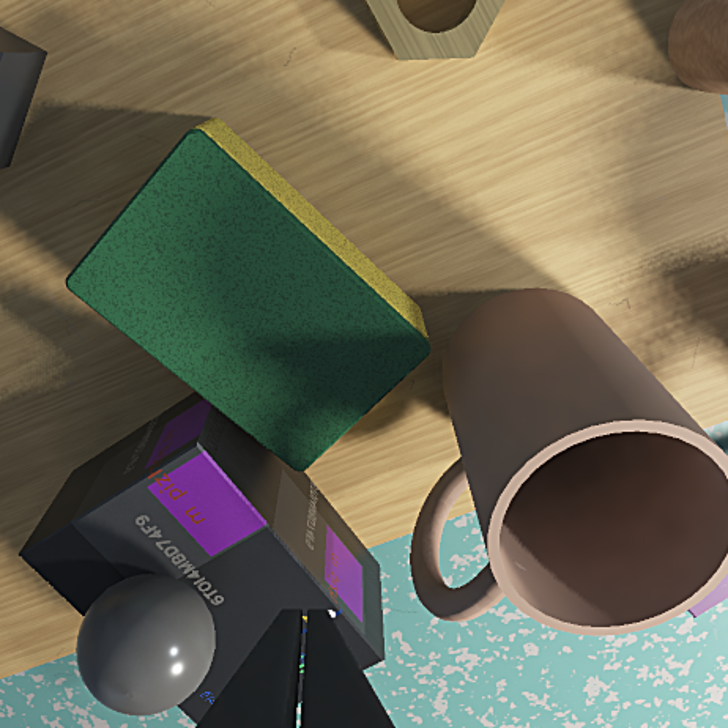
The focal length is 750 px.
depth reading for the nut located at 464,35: 22.5 cm
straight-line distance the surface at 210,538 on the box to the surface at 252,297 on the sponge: 8.2 cm
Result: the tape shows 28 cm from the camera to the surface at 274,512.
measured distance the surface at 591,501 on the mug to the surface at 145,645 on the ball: 16.3 cm
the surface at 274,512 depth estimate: 28 cm
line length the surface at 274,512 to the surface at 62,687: 19.3 cm
